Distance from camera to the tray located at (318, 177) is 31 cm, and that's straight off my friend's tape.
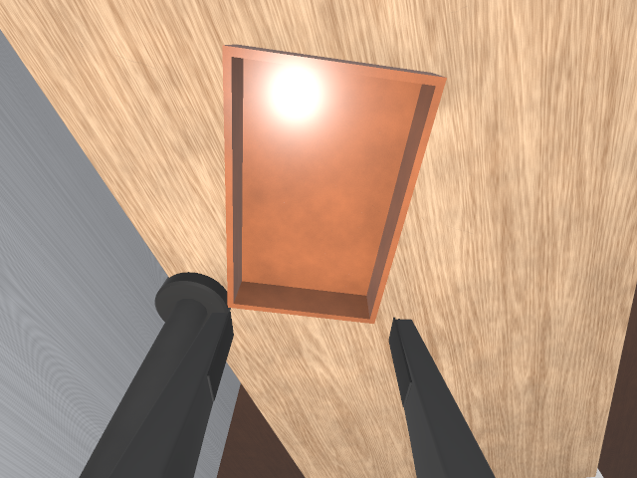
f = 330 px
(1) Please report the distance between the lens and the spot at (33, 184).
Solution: ~54.5 cm
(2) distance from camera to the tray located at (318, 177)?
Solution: 31 cm
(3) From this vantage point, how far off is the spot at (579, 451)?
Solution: ~54.3 cm
